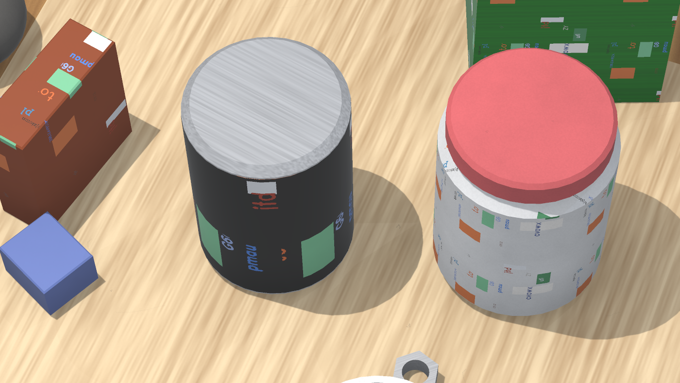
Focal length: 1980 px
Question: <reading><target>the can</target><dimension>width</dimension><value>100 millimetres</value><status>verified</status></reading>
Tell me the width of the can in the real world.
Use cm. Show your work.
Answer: Physical size = 10.0 cm (from the question)
Answer: 10.0 cm
